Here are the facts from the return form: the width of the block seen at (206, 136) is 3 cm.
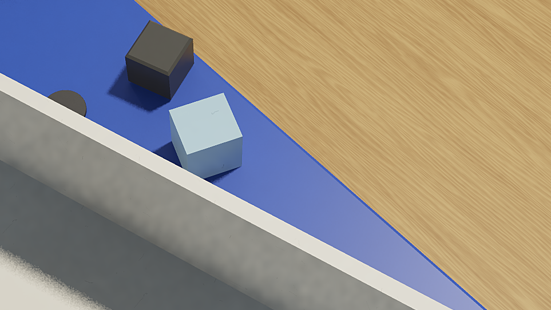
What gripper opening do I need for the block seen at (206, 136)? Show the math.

True size = 3.0 cm (from the question)
So the width is 3.0 cm.
